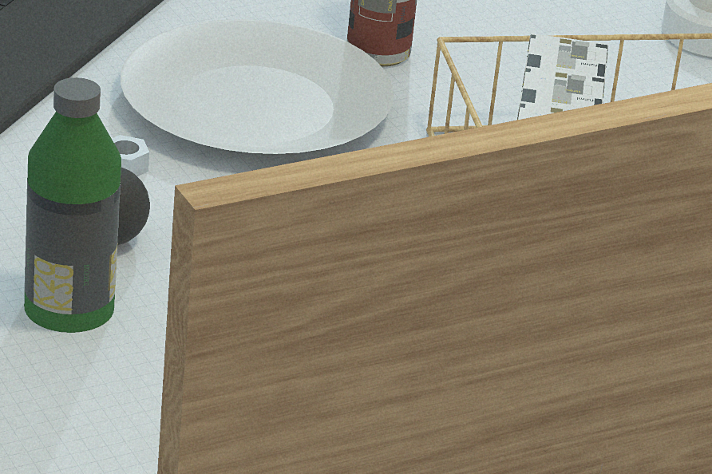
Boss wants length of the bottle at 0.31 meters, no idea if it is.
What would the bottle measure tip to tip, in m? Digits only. 0.18
